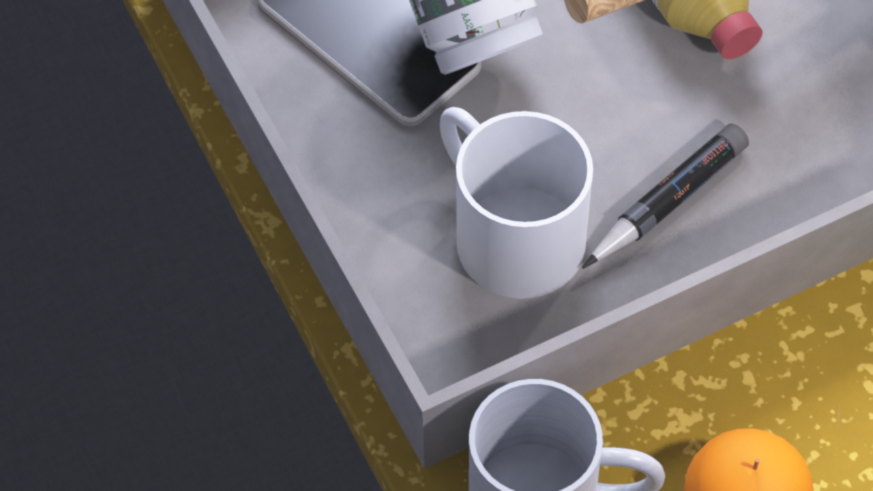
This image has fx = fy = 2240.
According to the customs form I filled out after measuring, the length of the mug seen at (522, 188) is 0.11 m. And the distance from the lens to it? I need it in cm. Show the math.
Real size ≈ 11.0 cm (your figure)
Opposite edges: (507, 297), (518, 111)
Size in the image = √((518 - 507)² + (297 - 111)²) = 186 px
Depth = focal length · real size / size in the image = 2240 · 11.0 / 186 = 132.5 cm
